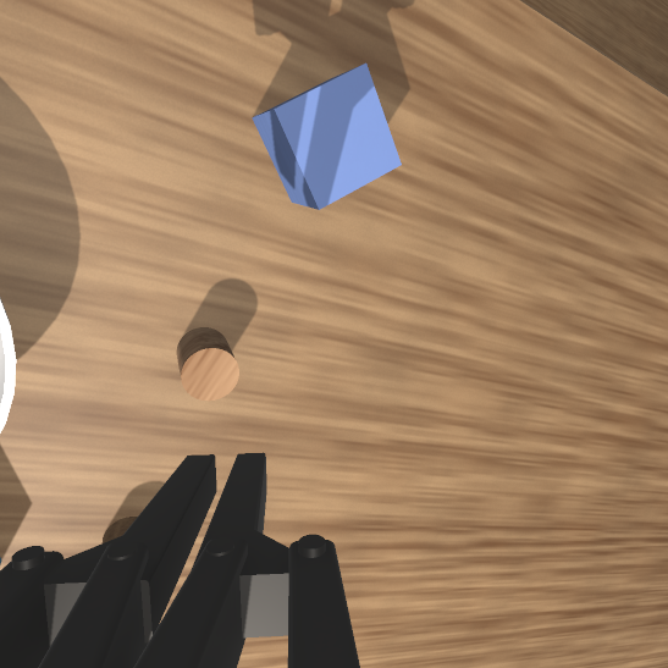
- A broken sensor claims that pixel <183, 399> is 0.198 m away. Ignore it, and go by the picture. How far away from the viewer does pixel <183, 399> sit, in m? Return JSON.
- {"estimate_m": 0.229}
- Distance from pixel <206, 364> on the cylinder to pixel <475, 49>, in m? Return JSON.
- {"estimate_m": 0.19}
